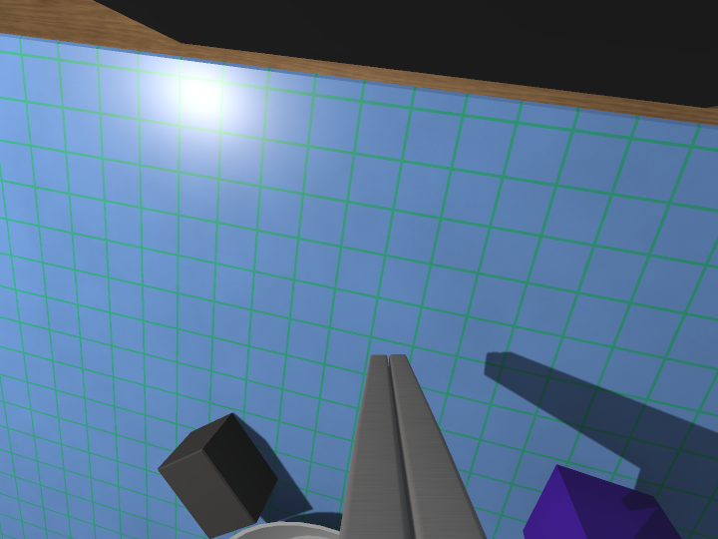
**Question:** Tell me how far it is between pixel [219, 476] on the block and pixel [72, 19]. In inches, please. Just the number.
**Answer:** 51.5

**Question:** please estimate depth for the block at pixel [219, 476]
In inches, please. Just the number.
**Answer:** 8.9

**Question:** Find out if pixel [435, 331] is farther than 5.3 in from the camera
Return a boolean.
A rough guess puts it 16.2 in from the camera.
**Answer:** True

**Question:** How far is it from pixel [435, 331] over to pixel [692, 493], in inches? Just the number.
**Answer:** 6.7

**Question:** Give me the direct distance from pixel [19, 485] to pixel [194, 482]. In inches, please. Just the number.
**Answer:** 8.7

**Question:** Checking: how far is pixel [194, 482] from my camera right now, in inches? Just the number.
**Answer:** 9.1

